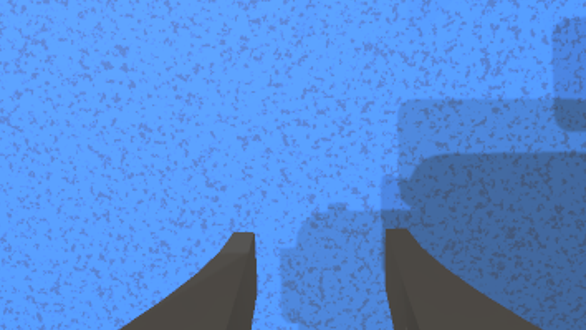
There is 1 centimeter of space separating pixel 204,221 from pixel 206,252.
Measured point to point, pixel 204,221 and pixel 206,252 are 1 centimeter apart.
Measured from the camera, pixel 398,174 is 15.6 centimeters away.
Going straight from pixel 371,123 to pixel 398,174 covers 1.7 centimeters.
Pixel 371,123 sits 15.2 centimeters from the camera.
